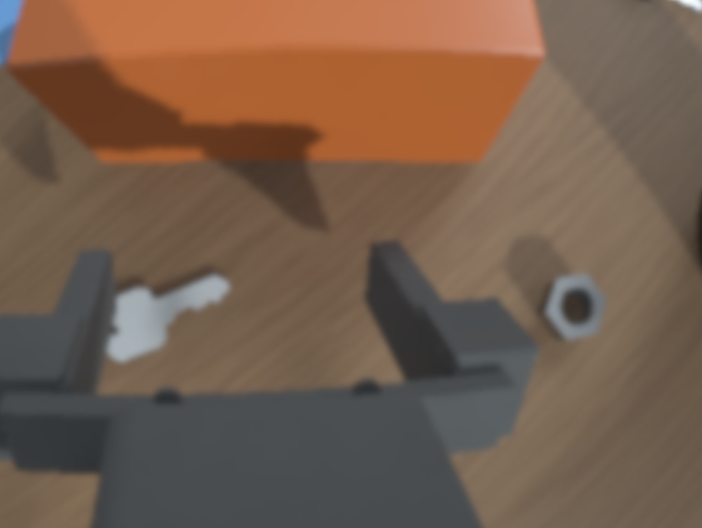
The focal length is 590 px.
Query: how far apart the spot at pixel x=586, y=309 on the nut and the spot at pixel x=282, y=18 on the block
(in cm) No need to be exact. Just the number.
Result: 13
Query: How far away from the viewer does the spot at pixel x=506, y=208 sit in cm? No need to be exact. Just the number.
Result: 20
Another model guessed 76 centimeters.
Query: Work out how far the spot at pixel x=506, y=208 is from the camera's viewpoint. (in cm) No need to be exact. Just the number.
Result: 20
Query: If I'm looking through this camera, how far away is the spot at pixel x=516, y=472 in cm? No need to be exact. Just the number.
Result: 18
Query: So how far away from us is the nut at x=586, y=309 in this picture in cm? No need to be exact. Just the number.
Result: 19
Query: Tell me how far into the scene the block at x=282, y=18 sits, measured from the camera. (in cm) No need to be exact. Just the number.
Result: 13
